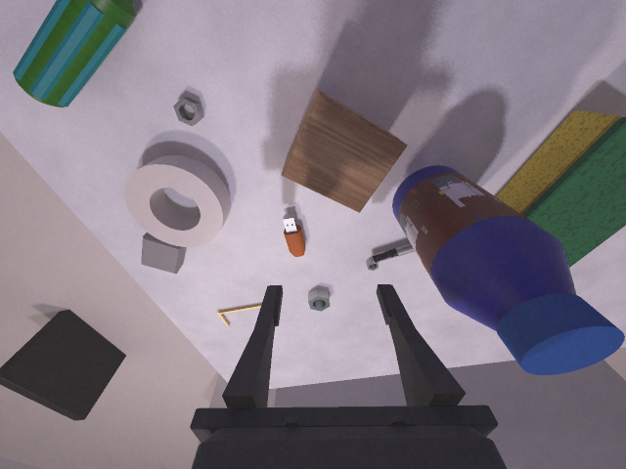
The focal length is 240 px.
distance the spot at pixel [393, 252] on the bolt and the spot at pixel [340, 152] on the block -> approx. 0.106 m
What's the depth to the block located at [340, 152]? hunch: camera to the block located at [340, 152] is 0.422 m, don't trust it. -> approx. 0.121 m
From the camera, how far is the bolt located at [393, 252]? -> approx. 0.194 m
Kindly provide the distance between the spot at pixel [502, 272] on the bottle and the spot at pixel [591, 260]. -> approx. 0.212 m
